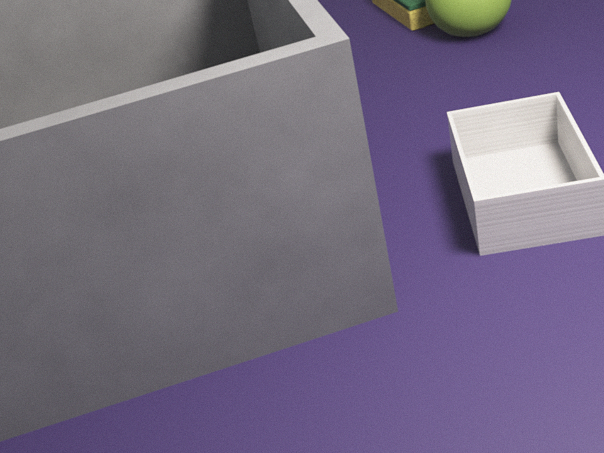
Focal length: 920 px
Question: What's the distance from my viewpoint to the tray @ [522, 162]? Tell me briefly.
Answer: 61.9 cm, roughly.

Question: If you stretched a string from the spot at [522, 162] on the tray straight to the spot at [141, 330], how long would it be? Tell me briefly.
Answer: Somewhere around 28.6 cm.

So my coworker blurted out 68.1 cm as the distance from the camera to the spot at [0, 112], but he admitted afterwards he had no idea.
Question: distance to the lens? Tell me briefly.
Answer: About 66.2 cm from the camera.

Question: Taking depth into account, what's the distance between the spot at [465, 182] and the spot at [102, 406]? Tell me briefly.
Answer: I'd say 25.4 cm.

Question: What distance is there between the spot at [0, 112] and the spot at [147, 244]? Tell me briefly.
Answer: Looks like 26.2 cm.

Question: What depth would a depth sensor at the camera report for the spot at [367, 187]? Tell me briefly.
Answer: Roughly 47.5 cm from the viewpoint.

